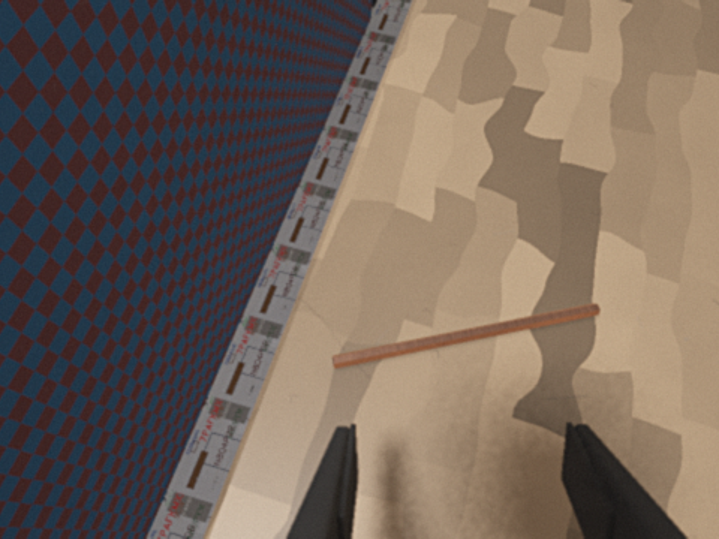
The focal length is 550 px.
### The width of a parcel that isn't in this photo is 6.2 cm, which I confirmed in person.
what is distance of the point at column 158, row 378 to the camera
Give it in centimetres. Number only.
83.9

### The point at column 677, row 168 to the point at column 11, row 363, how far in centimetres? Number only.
56.6

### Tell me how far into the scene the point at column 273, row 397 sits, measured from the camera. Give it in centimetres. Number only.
14.9

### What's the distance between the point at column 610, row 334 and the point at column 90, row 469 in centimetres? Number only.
73.8

